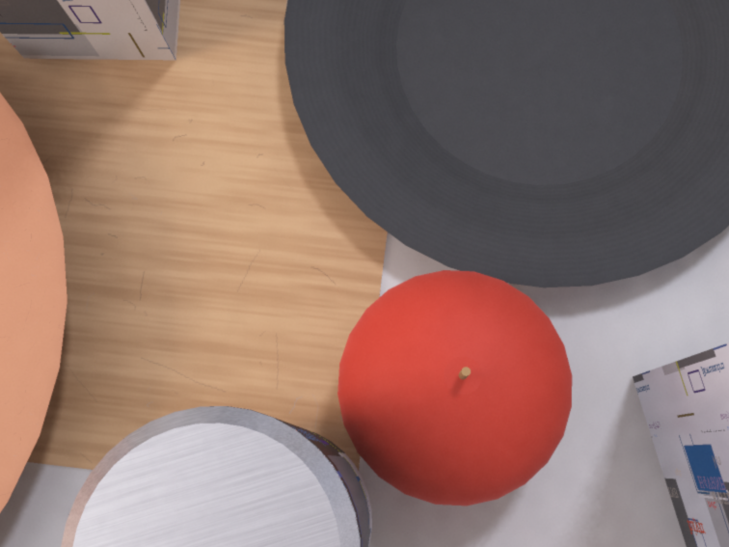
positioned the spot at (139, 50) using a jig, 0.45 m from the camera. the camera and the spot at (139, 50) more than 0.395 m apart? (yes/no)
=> Yes.
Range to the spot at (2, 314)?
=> The depth is 0.413 m.
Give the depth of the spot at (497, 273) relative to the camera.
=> 0.405 m from the camera.
